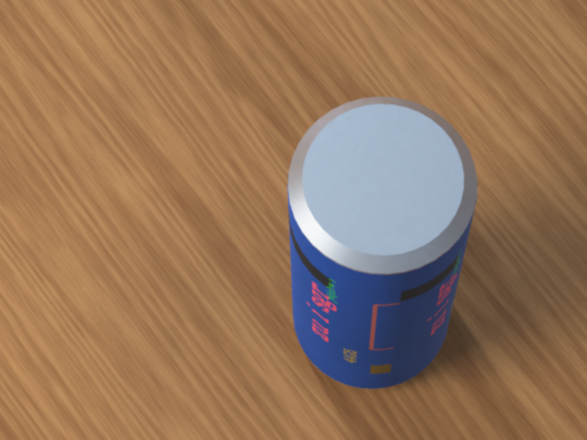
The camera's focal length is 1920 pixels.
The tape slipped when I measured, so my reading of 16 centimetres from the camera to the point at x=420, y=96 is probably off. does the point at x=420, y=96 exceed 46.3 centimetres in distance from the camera yes
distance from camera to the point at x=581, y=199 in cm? approximately 67.1 centimetres
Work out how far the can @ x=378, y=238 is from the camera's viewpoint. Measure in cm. approximately 52.6 centimetres
